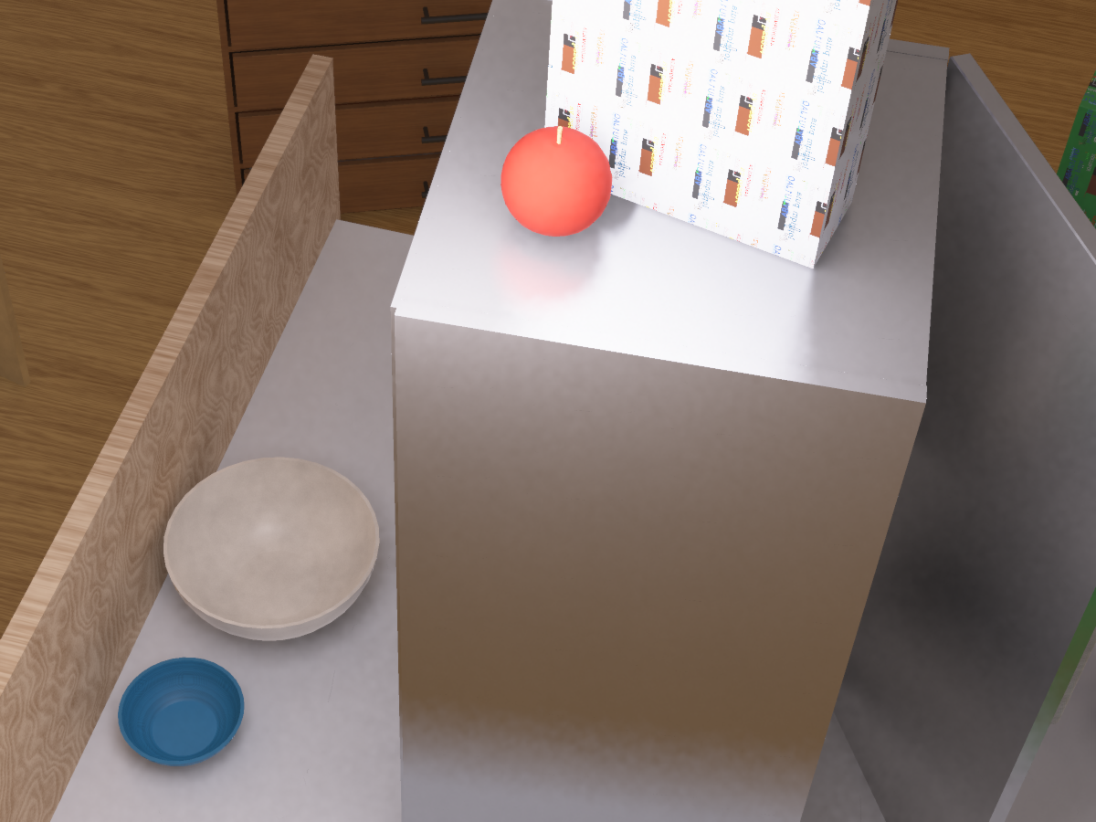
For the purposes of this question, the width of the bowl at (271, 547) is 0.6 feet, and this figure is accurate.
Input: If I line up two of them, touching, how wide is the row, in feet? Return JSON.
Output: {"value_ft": 1.2}
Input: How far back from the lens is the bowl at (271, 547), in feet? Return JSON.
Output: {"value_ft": 5.6}
